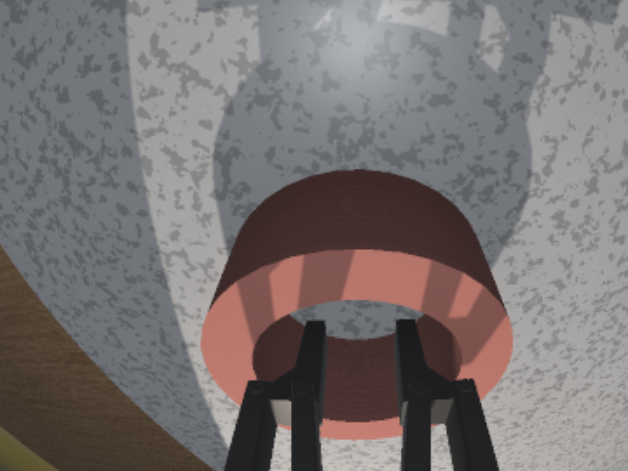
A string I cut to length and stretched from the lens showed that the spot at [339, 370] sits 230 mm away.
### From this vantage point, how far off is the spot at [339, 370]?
230 mm

